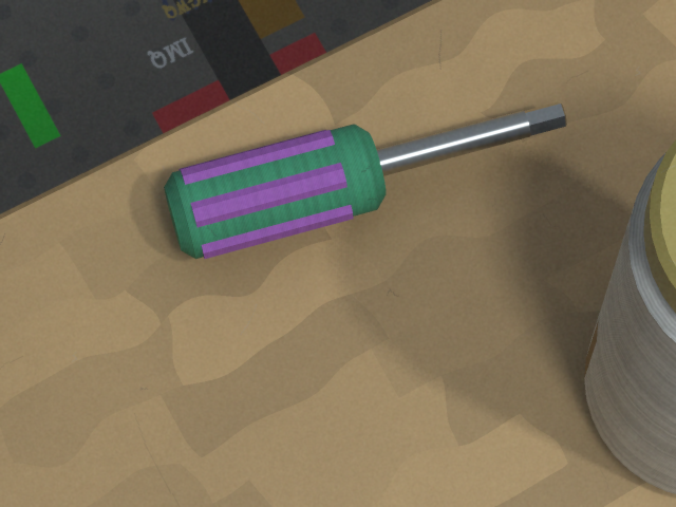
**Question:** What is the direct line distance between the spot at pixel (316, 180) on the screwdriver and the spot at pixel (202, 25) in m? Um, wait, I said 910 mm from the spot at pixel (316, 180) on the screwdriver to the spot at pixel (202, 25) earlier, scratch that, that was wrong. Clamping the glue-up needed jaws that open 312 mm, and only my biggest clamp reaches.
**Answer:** My estimate is 0.991 meters.

